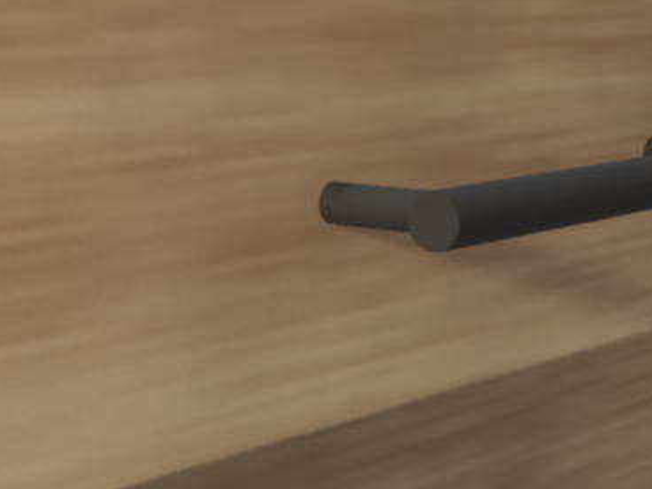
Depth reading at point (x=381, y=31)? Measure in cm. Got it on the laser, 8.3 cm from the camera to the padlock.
37.5
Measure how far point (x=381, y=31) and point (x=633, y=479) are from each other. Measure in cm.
22.1
